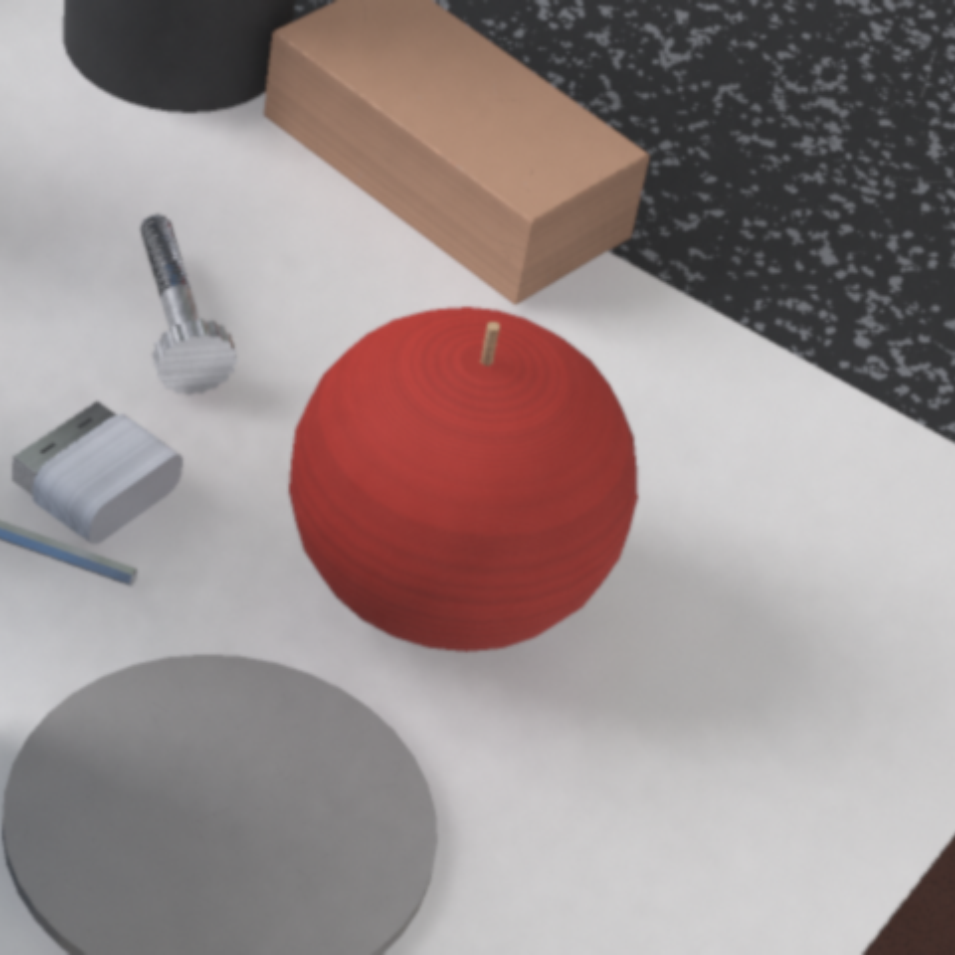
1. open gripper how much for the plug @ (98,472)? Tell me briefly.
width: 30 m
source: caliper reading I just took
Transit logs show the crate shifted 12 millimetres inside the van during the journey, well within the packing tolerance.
Roughly 30 millimetres. The 30 m figure must have the wrong number or unit.
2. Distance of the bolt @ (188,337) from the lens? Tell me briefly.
Depth: 743 millimetres.
